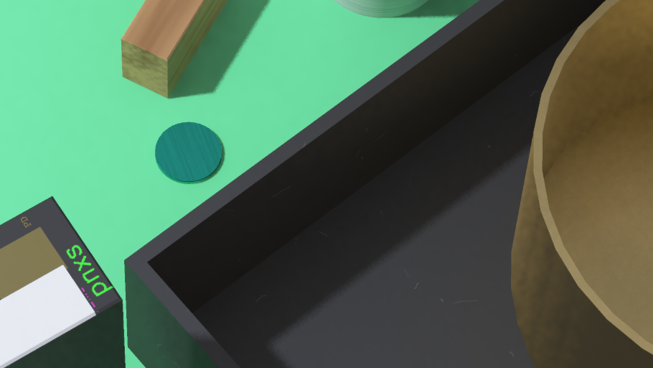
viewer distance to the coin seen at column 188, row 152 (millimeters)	1056
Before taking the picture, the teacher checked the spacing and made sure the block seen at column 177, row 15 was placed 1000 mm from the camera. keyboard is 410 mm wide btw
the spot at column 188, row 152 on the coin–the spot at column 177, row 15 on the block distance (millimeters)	49
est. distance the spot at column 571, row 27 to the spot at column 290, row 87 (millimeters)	105
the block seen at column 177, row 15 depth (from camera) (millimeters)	1000
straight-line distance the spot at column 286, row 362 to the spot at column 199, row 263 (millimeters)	52
